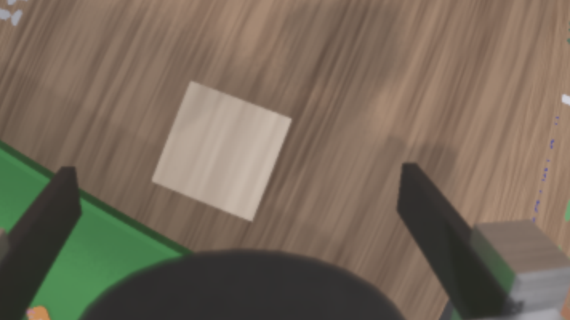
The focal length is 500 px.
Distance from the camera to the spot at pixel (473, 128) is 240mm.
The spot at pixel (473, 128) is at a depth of 240mm.
